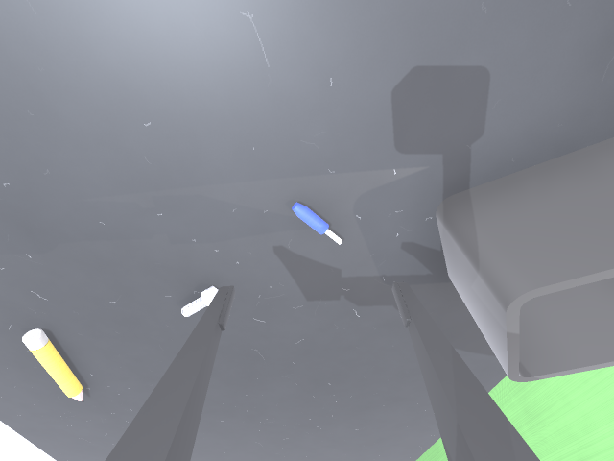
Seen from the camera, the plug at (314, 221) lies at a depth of 0.19 m.
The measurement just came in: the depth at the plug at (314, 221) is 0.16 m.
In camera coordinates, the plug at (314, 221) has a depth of 0.16 m.
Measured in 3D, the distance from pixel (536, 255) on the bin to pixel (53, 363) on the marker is 0.36 m.
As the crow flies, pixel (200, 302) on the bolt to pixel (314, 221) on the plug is 0.11 m.
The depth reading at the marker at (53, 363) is 0.24 m.
